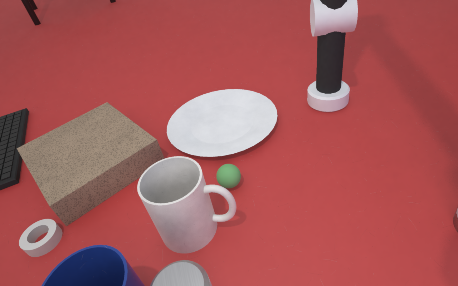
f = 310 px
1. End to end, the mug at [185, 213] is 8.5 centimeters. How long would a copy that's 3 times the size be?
25.5 centimeters
